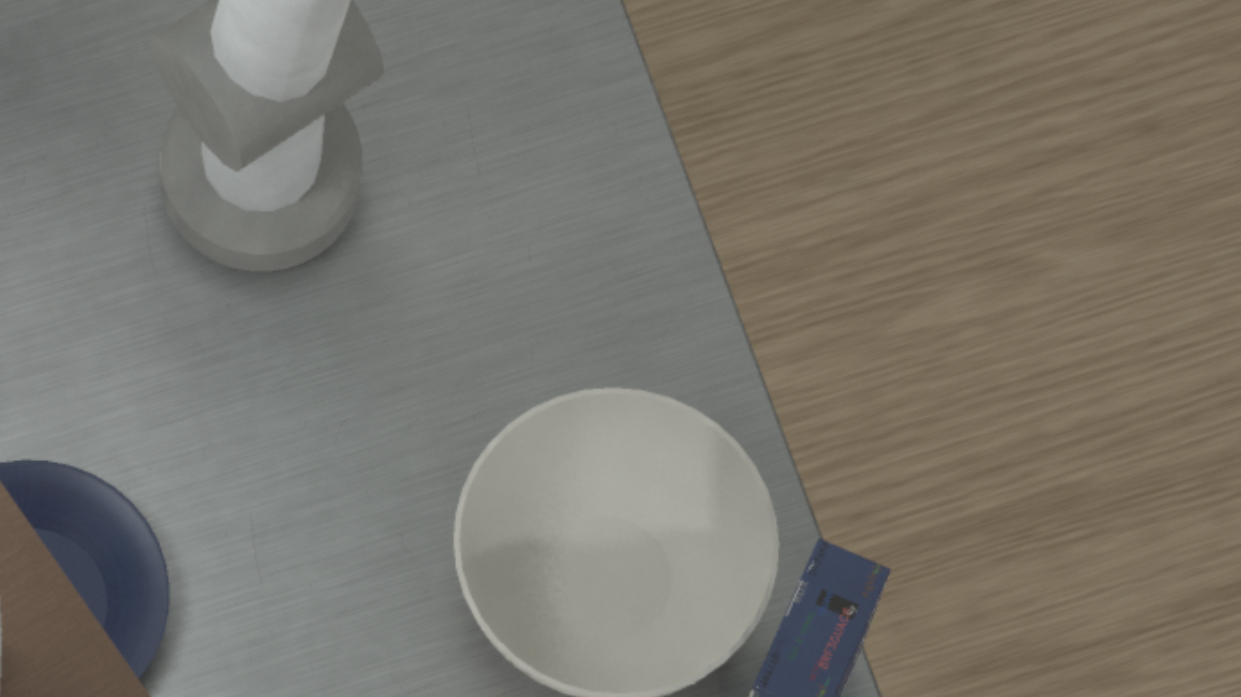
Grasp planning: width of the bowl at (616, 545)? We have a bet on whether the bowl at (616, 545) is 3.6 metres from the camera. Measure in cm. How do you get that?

Distance ≈ 342.8 cm
Opposite edges: (502, 431), (728, 656)
Size in the image = √((728 - 502)² + (656 - 431)²) = 319 px
Focal length ≈ 6810 px
Physical size = distance · size in the image / focal length = 342.8 · 319 / 6810 = 16.1 cm
